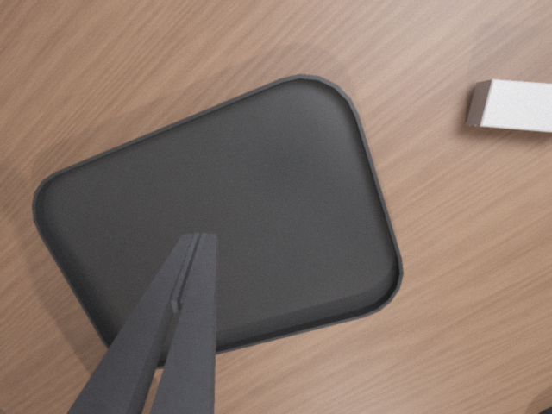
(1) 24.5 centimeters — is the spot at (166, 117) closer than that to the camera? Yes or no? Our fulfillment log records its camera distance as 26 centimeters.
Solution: No.
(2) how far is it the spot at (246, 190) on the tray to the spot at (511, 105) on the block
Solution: 19.9 centimeters.
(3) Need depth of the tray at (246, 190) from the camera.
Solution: 26.7 centimeters.
